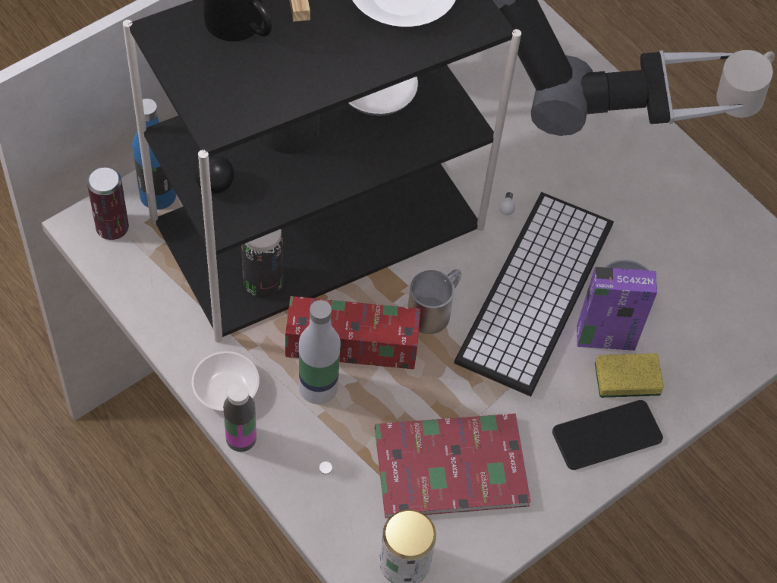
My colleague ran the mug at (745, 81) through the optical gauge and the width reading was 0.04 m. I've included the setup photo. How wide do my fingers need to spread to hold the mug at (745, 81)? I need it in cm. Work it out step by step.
Actual size ~ 4.0 cm (given)
There's nothing to calculate: the width is 4.0 cm.
